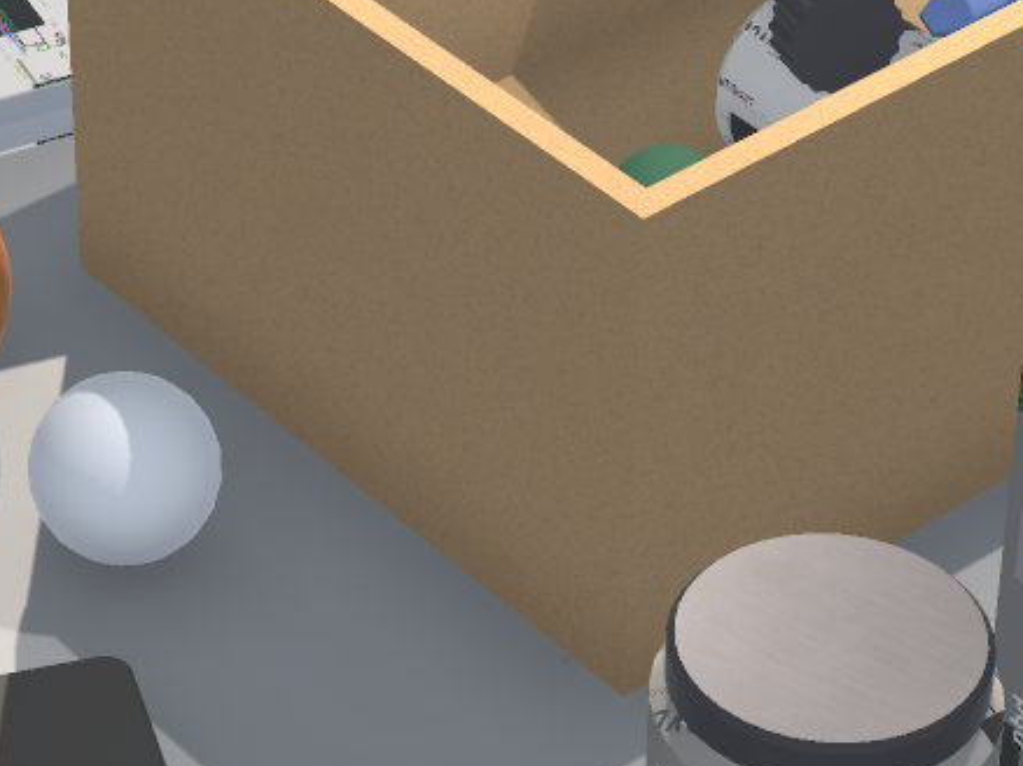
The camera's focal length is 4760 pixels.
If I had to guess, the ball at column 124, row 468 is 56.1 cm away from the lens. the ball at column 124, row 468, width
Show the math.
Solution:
Depth ~ 138.0 cm
Endpoints: (29, 468), (220, 468)
Span in the image = 220 - 29 = 191 px
True span = depth * span in the image / focal length = 138.0 * 191 / 4760 = 5.5 cm
